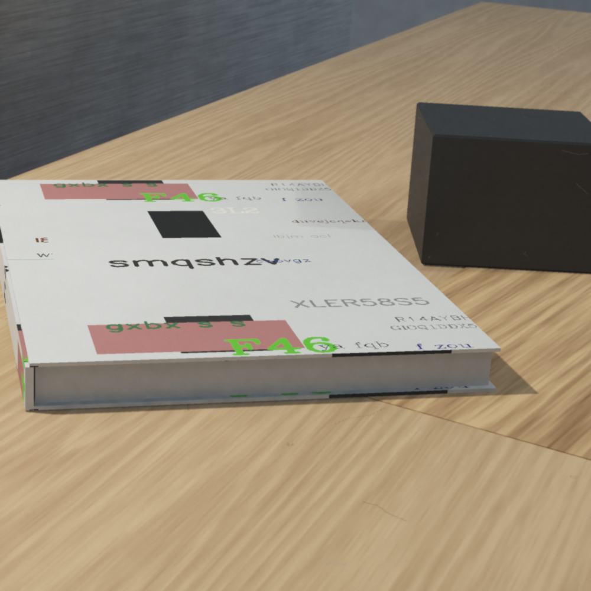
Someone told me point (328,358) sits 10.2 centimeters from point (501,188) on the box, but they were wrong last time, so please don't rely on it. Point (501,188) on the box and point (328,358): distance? approximately 13.5 centimeters
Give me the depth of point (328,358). approximately 36.5 centimeters
